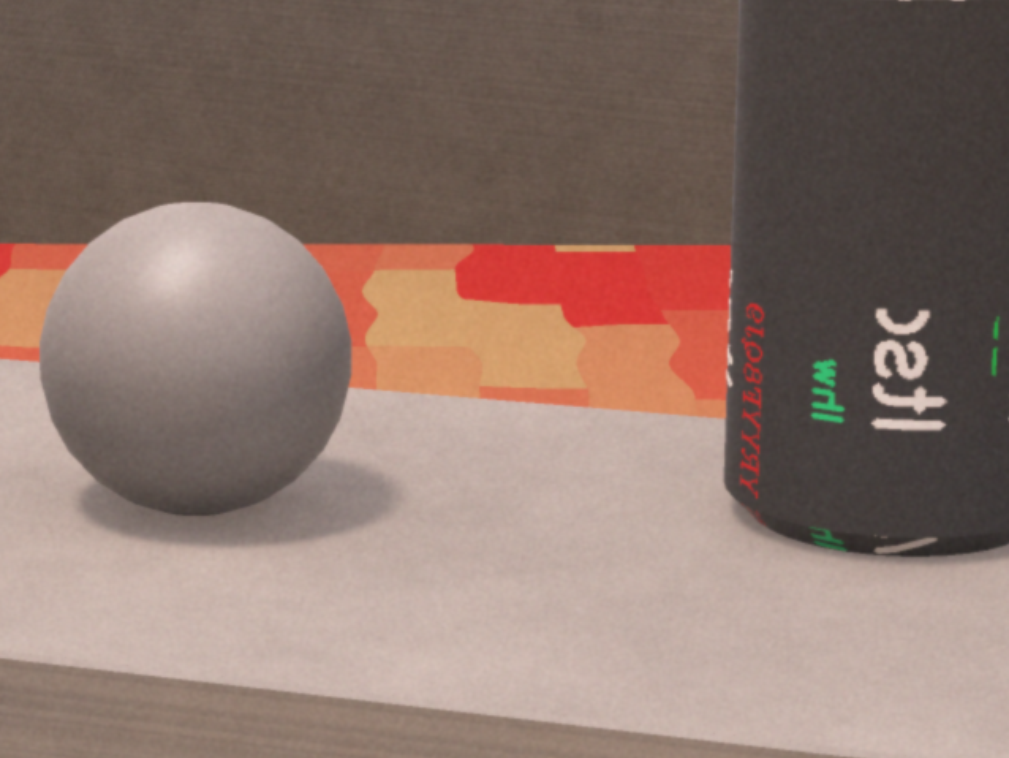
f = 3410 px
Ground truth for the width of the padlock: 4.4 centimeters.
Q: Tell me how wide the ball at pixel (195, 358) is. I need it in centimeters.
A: approximately 6.5 centimeters
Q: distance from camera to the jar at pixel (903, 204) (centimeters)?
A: approximately 67.2 centimeters
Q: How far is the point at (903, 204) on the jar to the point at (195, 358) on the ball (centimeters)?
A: approximately 14.4 centimeters
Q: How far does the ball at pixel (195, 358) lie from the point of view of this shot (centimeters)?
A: approximately 69.5 centimeters
